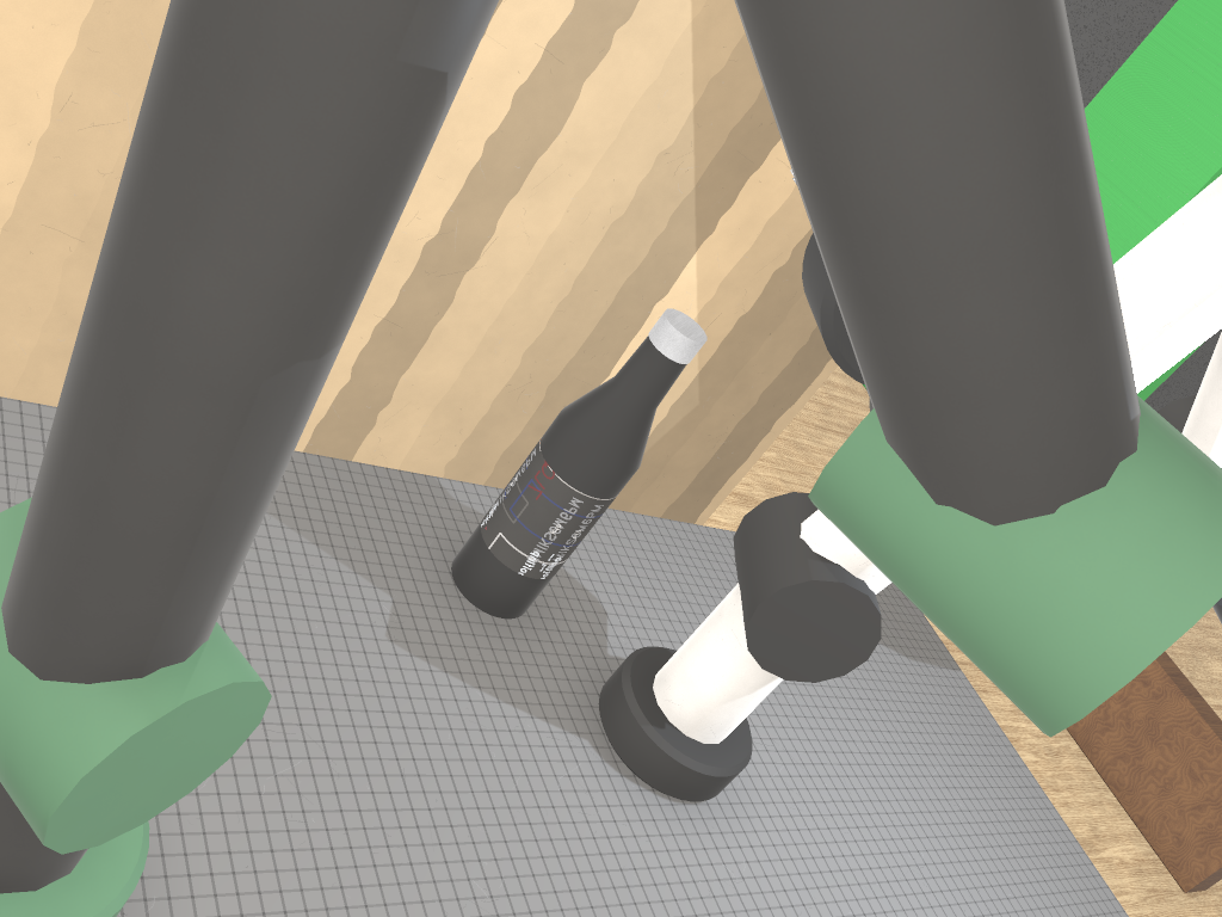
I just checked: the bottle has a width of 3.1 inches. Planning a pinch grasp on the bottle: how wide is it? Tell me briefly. Based on your figure, 3.1 inches.
